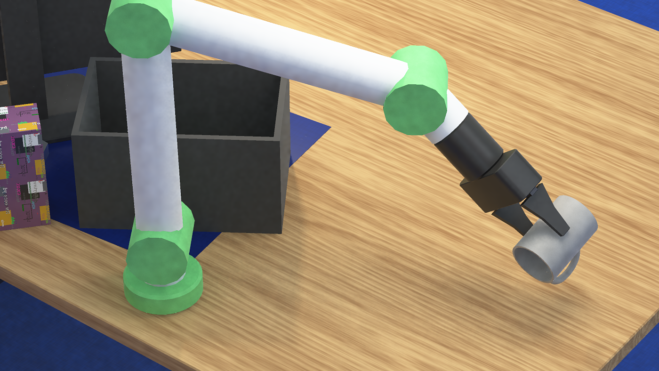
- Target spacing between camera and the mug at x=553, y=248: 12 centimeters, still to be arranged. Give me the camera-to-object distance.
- Estimated at 296 centimeters.
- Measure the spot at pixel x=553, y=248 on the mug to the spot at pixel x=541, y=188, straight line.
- I'd say 8 centimeters.
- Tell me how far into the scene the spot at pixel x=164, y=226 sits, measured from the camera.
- Roughly 300 centimeters.
